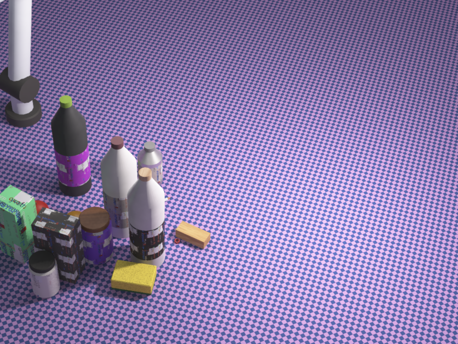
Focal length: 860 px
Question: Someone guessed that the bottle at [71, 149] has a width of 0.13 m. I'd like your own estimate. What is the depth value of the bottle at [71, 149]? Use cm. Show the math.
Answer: Real size ≈ 8.6 cm
Edge pixels: (54, 147), (87, 144)
Size in the image = √((87 − 54)² + (147 − 144)²) = 33 px
Depth = focal length × real size / size in the image = 860 × 8.6 / 33 = 224.1 cm
